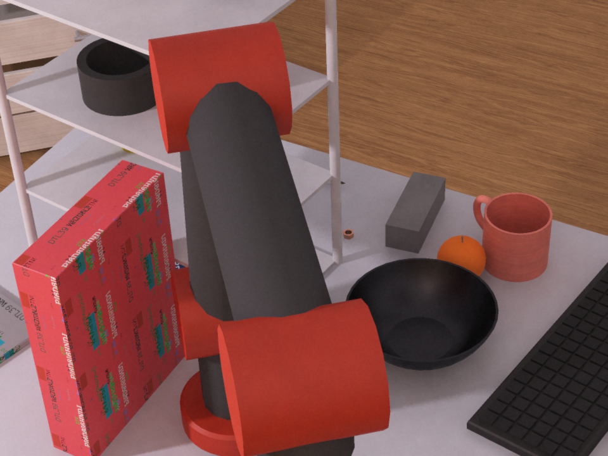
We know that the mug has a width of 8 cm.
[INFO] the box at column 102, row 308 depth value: 138 cm
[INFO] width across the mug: 8 cm
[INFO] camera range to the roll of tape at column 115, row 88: 145 cm
